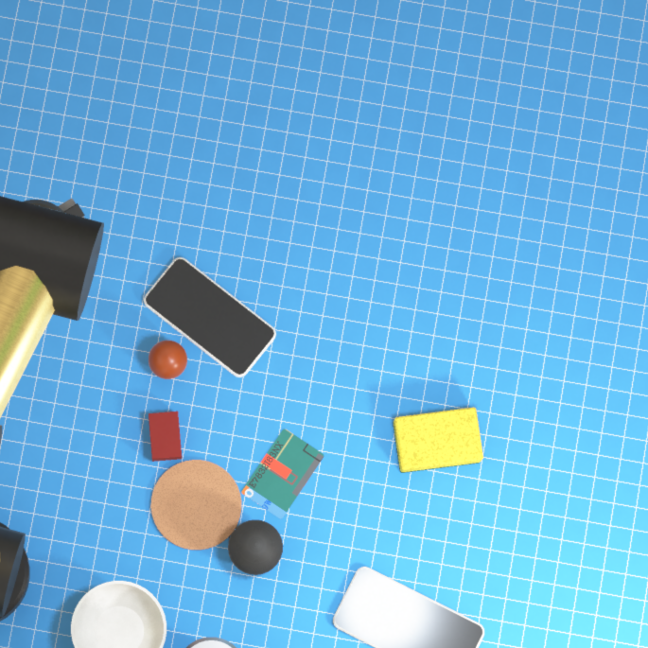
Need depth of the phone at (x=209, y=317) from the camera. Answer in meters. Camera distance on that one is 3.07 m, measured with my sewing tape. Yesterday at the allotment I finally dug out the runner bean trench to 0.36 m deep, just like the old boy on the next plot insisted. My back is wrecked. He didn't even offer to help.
3.07 m
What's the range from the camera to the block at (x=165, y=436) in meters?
3.04 m
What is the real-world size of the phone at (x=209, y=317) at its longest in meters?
0.14 m
